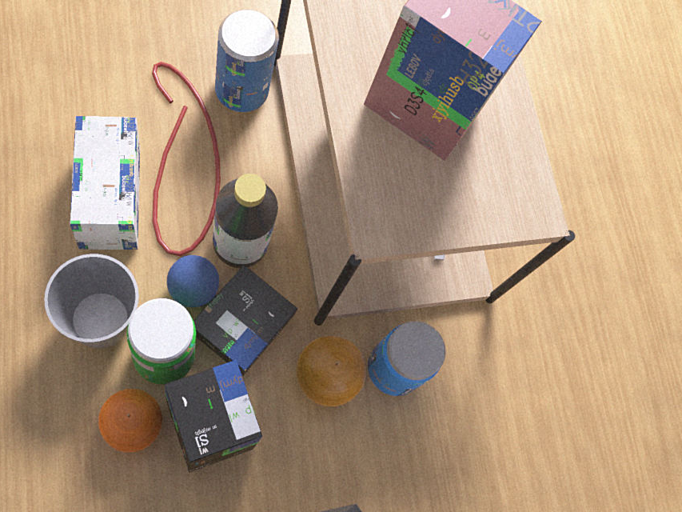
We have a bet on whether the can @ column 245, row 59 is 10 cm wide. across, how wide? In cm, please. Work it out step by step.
Depth ≈ 91.6 cm
Edges: (217, 59), (273, 62)
Apparent size = √((273 − 217)² + (62 − 59)²) = 56 px
Focal length ≈ 830 px
Real size = depth × apparent size ÷ focal length = 91.6 × 56 ÷ 830 = 6.2 cm
